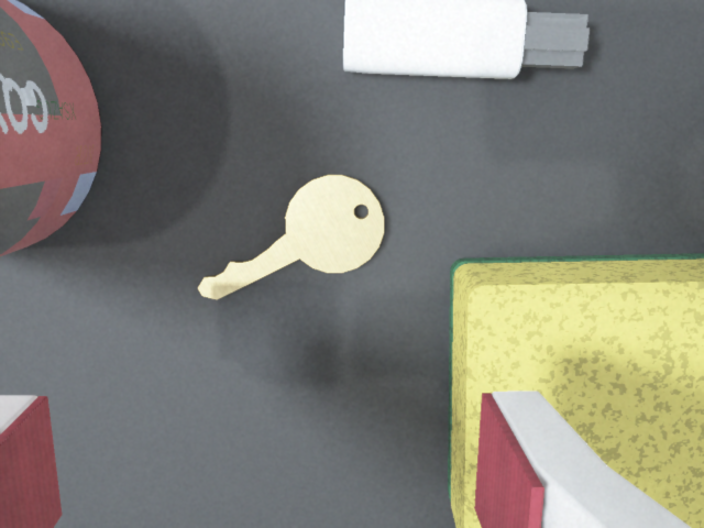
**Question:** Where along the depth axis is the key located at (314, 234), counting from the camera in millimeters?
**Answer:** 165 mm

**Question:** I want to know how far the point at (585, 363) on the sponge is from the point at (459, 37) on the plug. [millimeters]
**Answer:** 79 mm

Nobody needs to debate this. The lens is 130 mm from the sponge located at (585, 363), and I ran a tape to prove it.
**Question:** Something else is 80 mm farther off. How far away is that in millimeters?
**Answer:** 210 mm

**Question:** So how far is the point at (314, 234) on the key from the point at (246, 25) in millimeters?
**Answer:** 51 mm

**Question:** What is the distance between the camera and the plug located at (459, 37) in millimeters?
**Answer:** 134 mm

